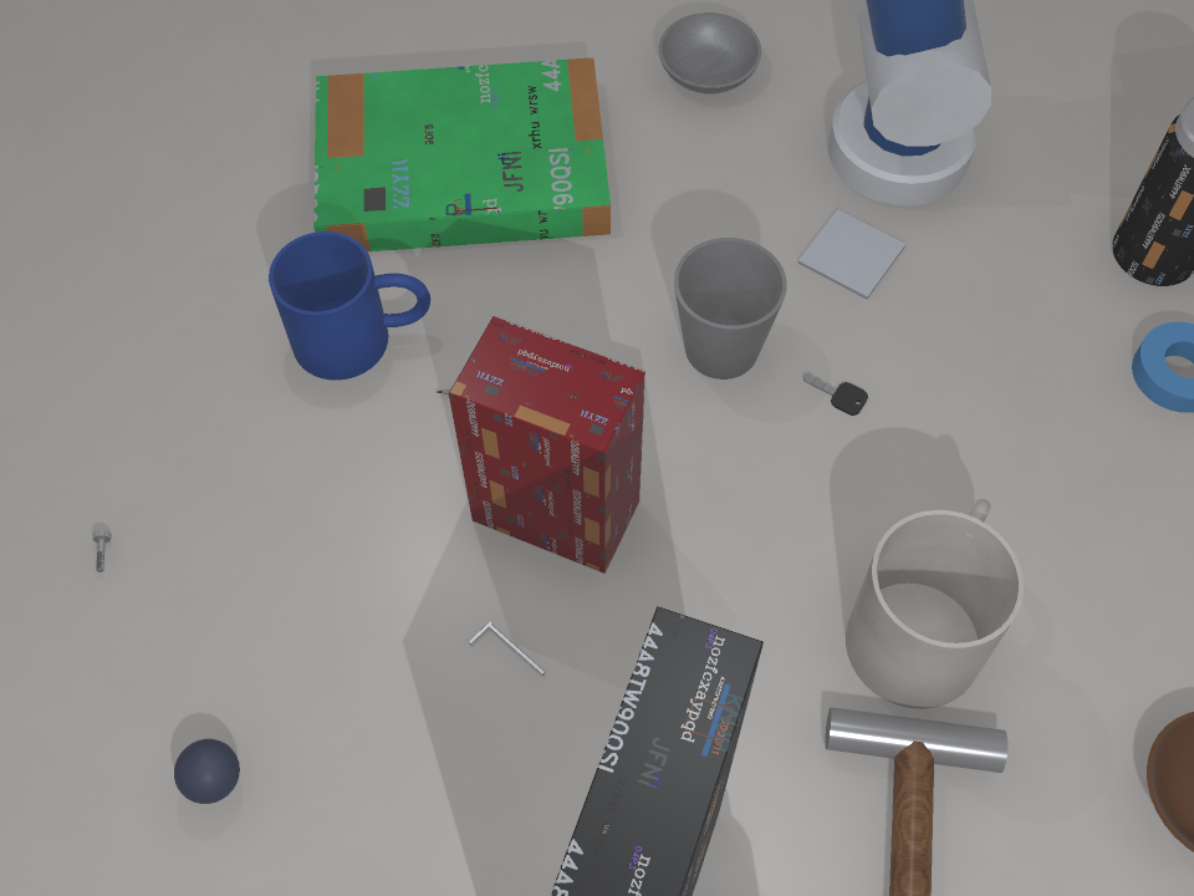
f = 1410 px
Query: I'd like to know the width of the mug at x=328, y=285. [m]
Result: 0.103 m
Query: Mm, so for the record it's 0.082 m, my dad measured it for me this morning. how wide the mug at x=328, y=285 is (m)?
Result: 0.082 m
